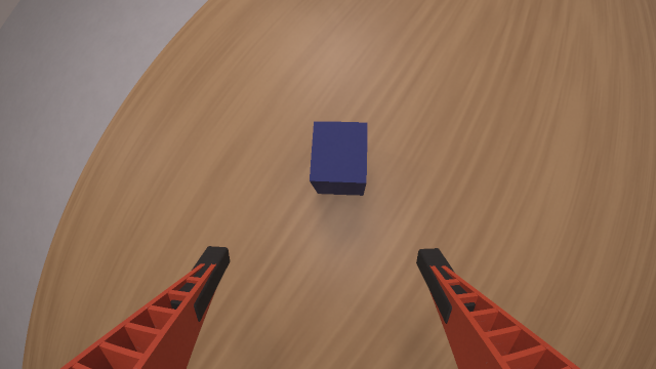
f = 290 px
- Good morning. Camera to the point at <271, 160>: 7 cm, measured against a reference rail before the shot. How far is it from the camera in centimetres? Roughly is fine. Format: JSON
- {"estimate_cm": 7}
